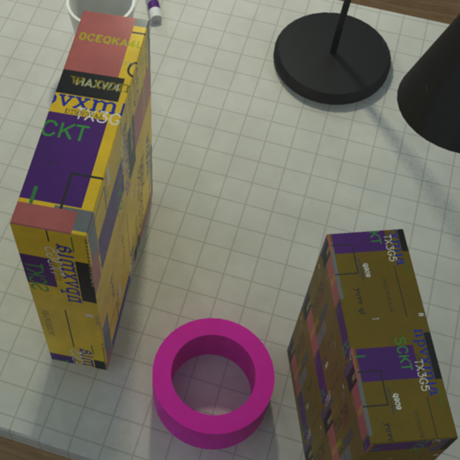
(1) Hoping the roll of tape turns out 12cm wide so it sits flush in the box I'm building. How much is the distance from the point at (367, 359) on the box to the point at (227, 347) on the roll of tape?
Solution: Approximately 23.3cm
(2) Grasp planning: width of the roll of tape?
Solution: Approximately 10.8cm
